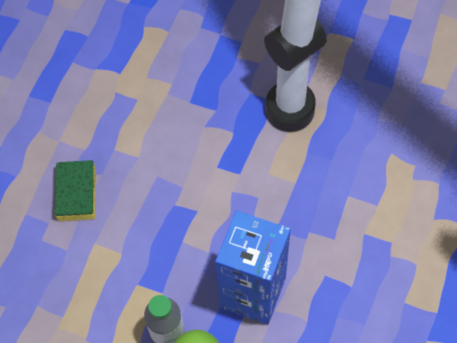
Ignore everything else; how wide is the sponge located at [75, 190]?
It measures about 62 millimetres.
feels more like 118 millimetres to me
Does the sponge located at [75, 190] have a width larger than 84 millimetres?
no
